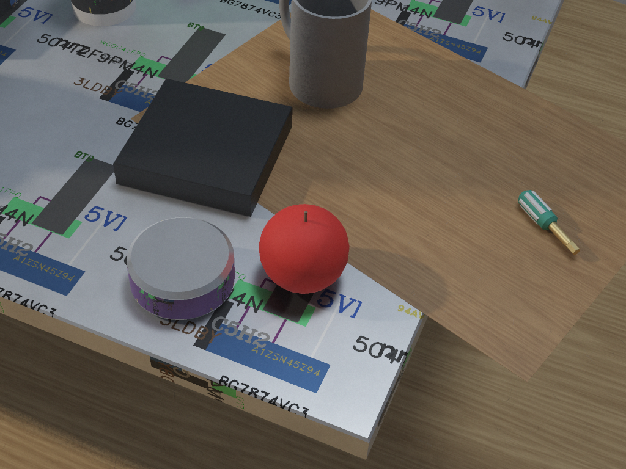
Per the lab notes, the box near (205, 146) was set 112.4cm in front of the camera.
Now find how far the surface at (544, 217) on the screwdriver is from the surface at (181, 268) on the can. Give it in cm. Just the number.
42.3
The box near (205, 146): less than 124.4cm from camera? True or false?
true
